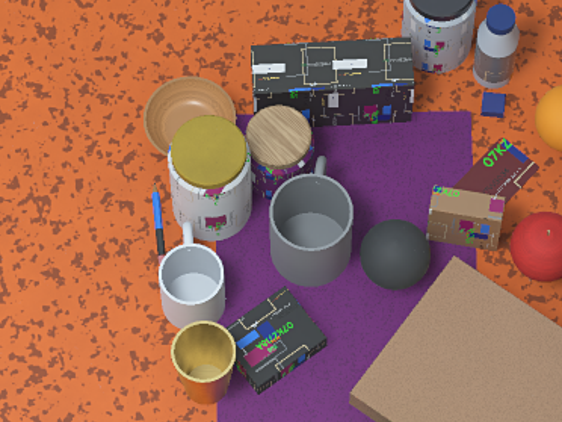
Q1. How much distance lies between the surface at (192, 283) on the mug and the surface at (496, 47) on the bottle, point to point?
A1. About 0.4 m

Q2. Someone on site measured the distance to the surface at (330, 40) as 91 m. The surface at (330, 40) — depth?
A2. I think there's been a mix-up: it looks like 3.15 m, not 91 m.

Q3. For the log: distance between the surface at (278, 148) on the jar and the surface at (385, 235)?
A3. About 0.14 m

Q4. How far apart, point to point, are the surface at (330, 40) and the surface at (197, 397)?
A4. About 0.44 m

